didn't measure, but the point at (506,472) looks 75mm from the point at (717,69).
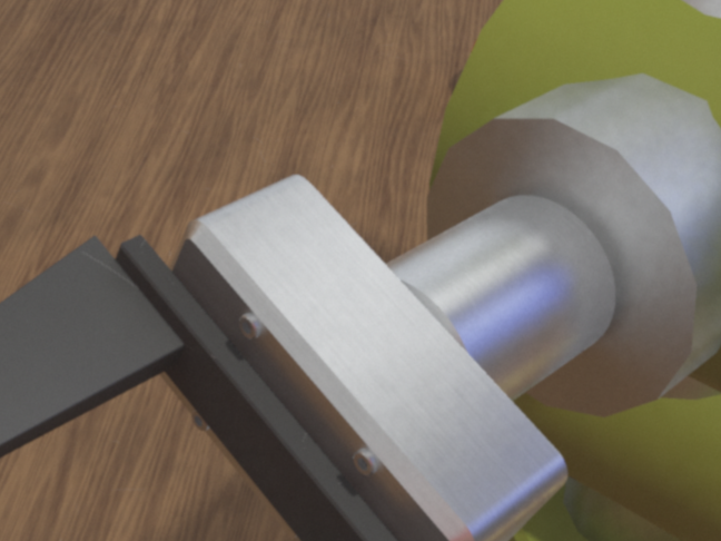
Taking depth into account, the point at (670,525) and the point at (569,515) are 72mm apart.
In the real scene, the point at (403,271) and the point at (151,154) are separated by 623mm, point to point.
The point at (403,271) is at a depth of 271mm.
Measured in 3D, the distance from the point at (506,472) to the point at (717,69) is 127mm.
